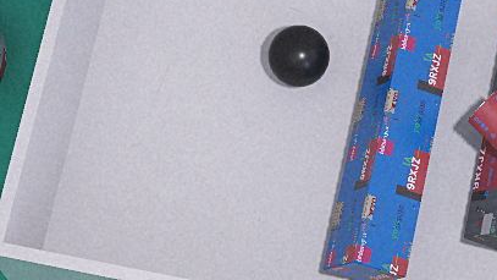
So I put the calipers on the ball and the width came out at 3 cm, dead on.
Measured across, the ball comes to 3 cm.
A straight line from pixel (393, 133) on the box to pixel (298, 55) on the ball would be 6 cm long.
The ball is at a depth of 113 cm.
